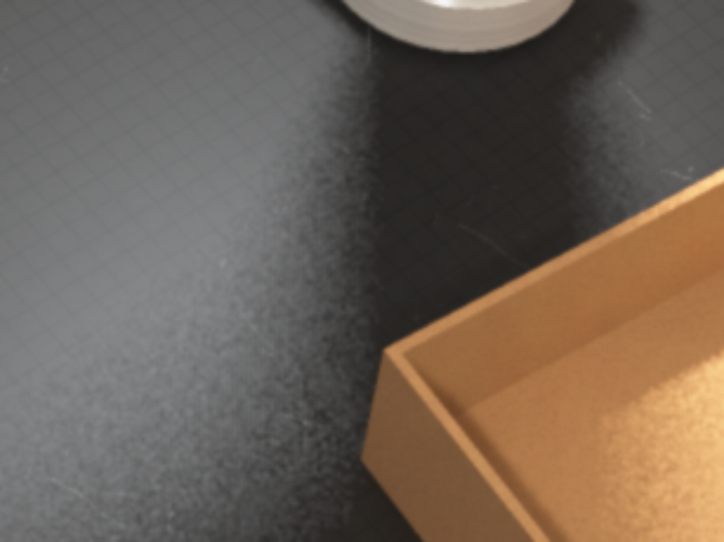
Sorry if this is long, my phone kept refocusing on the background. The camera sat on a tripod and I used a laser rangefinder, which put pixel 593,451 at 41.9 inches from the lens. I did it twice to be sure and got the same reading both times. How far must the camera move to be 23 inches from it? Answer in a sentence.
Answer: That would be 18.9 inches.
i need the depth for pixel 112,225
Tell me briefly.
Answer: 43.4 inches from the camera.
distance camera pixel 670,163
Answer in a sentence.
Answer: The camera is 45.2 inches from pixel 670,163.
